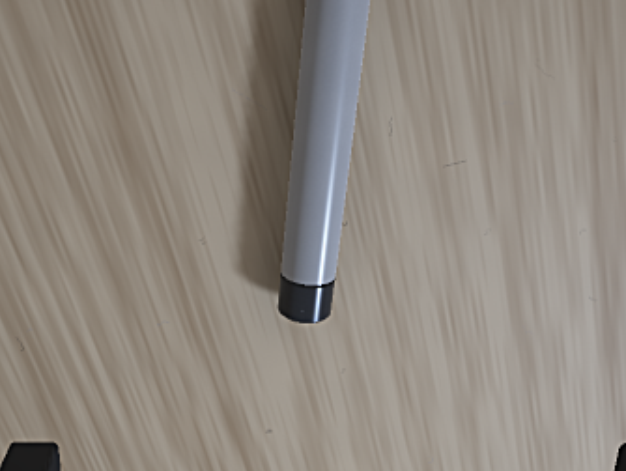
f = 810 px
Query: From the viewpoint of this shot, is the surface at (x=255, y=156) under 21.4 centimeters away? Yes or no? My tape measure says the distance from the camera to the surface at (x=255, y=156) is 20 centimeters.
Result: Yes.
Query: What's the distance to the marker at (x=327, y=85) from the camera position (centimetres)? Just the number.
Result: 18.1
